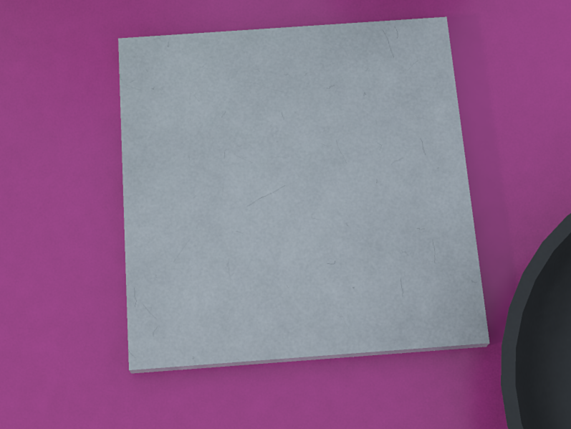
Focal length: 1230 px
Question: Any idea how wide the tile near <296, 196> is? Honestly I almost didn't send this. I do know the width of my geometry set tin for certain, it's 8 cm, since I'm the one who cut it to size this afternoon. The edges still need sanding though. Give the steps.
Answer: Distance ≈ 28.5 cm
Opposite edges: (124, 206), (467, 180)
Span in the image = sqrt((467 - 124)^2 + (206 - 180)^2) = 344 px
Real span = distance * span in the image / focal length = 28.5 * 344 / 1230 = 8.0 cm
